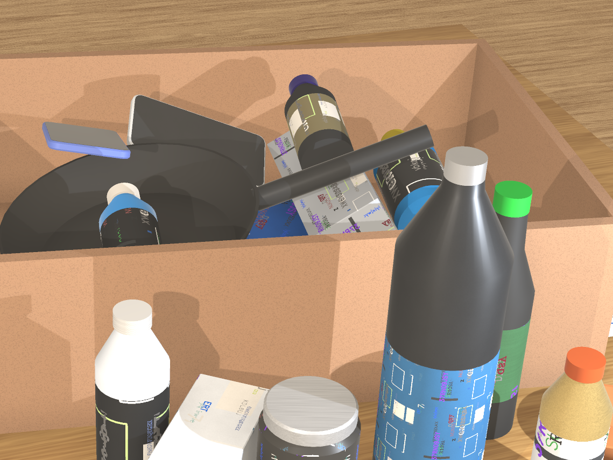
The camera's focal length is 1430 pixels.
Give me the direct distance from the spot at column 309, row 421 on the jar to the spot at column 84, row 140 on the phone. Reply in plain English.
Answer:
Straight-line distance, the spot at column 309, row 421 on the jar to the spot at column 84, row 140 on the phone: 0.401 metres.
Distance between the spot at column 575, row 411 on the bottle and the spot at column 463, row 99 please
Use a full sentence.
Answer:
Between the spot at column 575, row 411 on the bottle and the spot at column 463, row 99, the distance is 0.569 metres.
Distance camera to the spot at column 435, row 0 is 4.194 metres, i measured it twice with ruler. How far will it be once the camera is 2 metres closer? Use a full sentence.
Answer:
Going by the figure you gave, it's 2.194 metres.
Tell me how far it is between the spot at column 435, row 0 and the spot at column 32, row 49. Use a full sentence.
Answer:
The straight-line distance between the spot at column 435, row 0 and the spot at column 32, row 49 is 1.208 metres.
